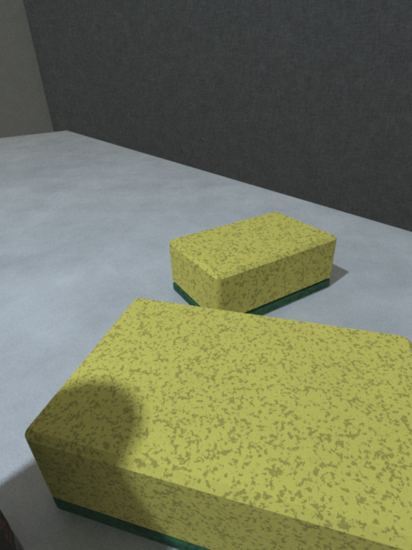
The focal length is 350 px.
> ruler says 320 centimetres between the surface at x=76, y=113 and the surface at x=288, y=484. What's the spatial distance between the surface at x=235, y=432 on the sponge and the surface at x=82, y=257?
Approximately 22.3 centimetres
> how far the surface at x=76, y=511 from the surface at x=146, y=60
Approximately 271.7 centimetres
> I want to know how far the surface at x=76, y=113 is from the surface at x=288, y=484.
320 centimetres
